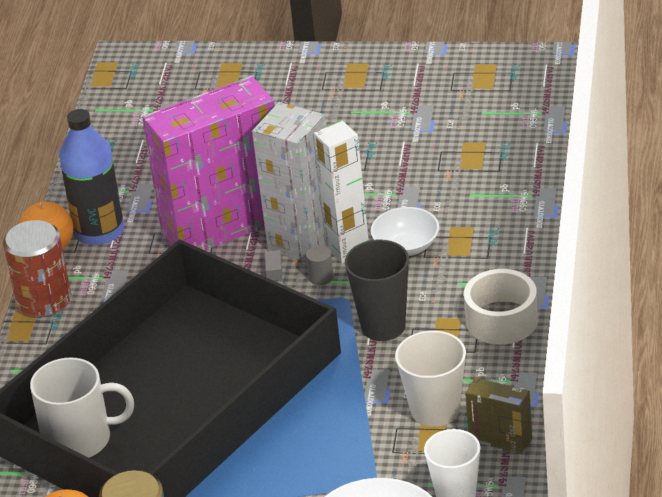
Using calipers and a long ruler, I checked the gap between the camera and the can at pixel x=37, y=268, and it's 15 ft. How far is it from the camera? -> 15 ft
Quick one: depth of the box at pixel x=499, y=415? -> 13.9 ft
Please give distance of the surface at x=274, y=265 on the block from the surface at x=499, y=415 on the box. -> 1.9 ft
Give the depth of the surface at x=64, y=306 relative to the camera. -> 15.3 ft
